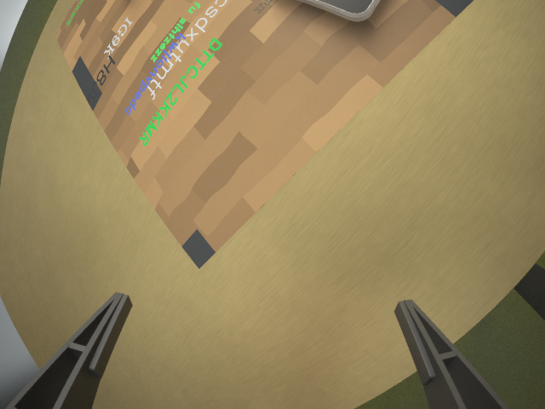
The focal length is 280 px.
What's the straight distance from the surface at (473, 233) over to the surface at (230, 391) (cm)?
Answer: 22.2
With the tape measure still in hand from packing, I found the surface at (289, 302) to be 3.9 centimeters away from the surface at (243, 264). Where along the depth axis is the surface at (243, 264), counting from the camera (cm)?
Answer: 18
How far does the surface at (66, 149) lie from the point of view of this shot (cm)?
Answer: 24.3
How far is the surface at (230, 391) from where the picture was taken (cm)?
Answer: 20.4
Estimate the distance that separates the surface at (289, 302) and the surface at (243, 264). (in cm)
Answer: 3.9
